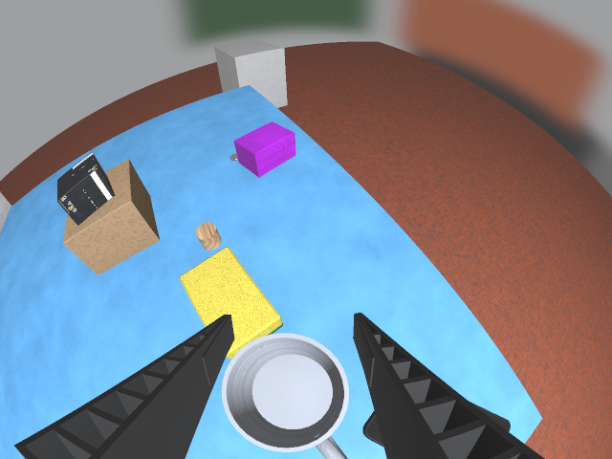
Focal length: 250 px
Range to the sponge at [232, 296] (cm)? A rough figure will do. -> 22
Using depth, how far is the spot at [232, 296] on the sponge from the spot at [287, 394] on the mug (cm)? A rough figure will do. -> 10
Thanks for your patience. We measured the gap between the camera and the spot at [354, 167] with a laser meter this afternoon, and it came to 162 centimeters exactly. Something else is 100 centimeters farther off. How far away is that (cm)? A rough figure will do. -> 262
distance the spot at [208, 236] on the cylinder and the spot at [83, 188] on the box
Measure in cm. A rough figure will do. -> 16
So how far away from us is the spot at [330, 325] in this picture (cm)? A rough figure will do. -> 23
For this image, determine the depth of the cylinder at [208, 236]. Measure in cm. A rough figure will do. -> 26
